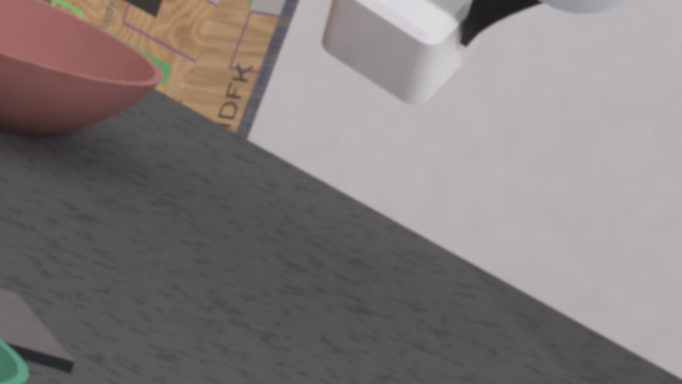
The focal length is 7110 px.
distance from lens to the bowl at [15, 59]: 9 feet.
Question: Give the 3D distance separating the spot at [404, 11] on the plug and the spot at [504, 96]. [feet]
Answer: I get 15 feet.

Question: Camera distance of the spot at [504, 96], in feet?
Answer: The camera is 24 feet from the spot at [504, 96].

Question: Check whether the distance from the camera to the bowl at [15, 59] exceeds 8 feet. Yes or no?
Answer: Yes

